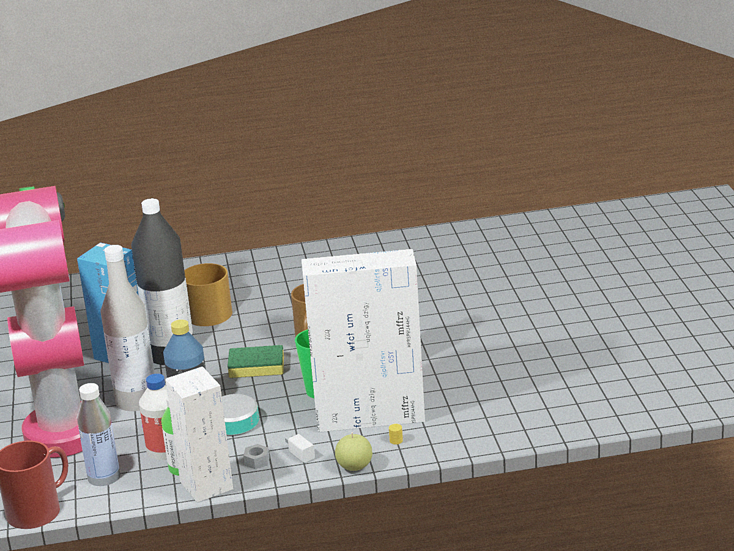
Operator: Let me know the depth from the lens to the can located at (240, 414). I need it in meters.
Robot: approximately 2.68 m
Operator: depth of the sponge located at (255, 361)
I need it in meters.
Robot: approximately 2.85 m
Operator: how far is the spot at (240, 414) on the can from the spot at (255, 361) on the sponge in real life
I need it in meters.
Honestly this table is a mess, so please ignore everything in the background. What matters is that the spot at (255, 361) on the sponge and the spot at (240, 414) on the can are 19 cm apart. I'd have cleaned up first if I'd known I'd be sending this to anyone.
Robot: 0.19 m
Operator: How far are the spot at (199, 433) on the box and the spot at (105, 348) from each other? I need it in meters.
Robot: approximately 0.52 m
